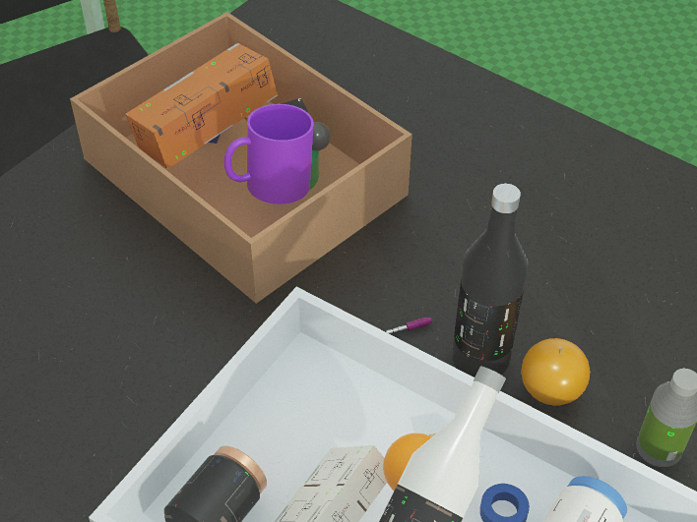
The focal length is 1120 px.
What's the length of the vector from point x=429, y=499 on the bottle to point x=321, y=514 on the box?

Straight line: 138 millimetres.

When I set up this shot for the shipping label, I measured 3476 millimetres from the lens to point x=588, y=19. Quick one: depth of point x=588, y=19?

3476 millimetres, as you mentioned.

